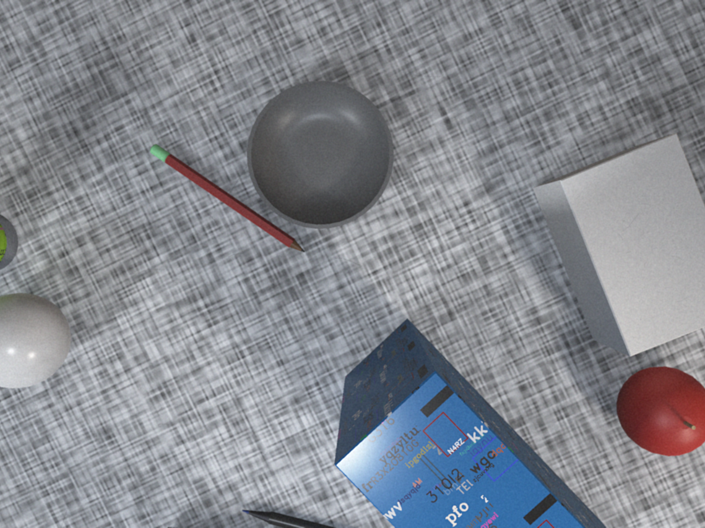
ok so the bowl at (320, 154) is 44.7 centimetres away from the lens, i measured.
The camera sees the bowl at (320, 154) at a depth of 44.7 centimetres.
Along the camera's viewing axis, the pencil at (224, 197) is 44.6 centimetres out.
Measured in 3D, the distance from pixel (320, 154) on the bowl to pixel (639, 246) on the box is 22.4 centimetres.
